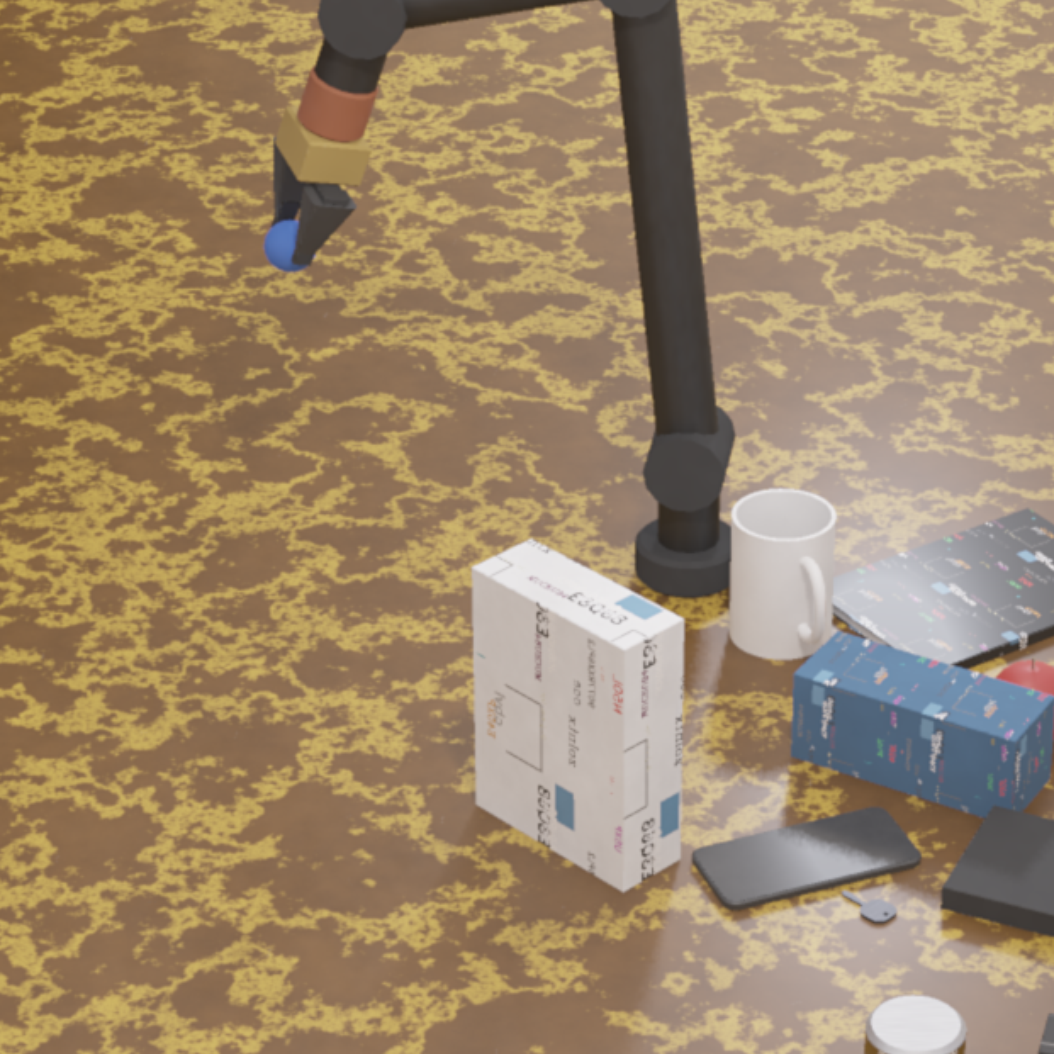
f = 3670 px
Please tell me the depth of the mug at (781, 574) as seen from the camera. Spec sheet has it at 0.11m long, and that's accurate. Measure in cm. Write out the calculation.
Physical size = 11.0 cm (given)
Opposite edges: (780, 657), (784, 489)
Apparent size = √((784 − 780)² + (657 − 489)²) = 168 px
Distance = focal length × physical size / apparent size = 3670 × 11.0 / 168 = 240.3 cm
